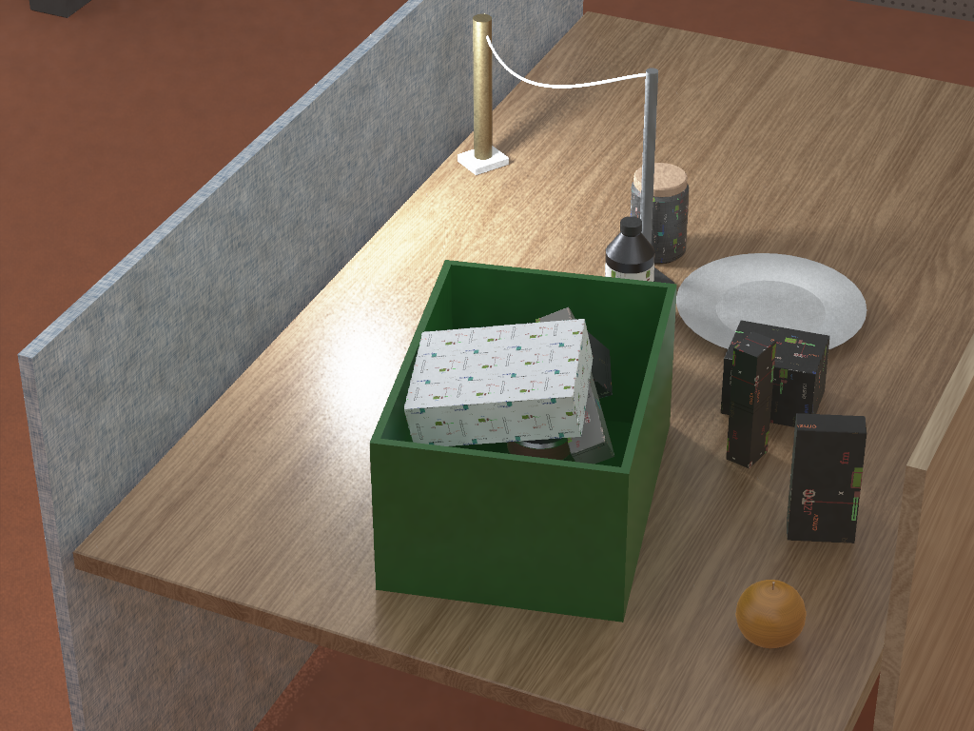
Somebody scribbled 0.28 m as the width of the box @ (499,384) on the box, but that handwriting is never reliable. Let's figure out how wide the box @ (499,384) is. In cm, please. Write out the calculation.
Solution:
Depth ≈ 271.5 cm
Opposite edges: (408, 390), (589, 377)
Size in the image = √((589 − 408)² + (390 − 377)²) = 181 px
Focal length ≈ 2290 px
Real size = depth × size in the image / focal length = 271.5 × 181 / 2290 = 21.5 cm
